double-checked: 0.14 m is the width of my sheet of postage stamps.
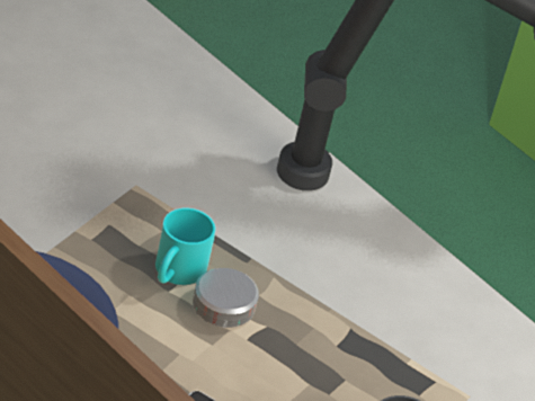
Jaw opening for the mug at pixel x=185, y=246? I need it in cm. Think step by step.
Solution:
Depth ≈ 281.2 cm
Opposite edges: (160, 242), (210, 251)
Size in the image = √((210 - 160)² + (251 - 242)²) = 51 px
Focal length ≈ 2100 px
True size = depth × size in the image / focal length = 281.2 × 51 / 2100 = 6.8 cm
